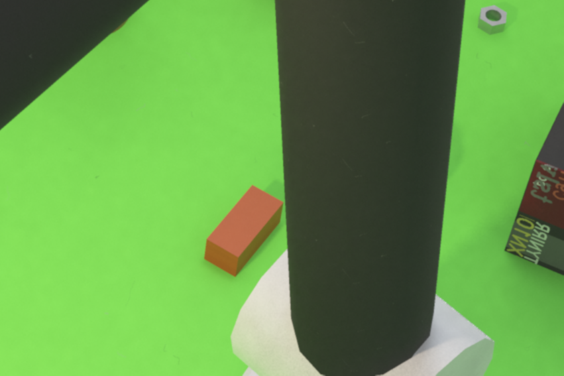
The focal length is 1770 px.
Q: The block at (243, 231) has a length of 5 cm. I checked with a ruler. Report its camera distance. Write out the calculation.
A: Actual size ~ 5.0 cm (from the question)
Opposite edges: (215, 265), (271, 195)
Size in pixels = sqrt((271 - 215)**2 + (265 - 195)**2) = 90 px
Distance from the camera = focal length * actual size / size in pixels = 1770 * 5.0 / 90 = 98.3 cm
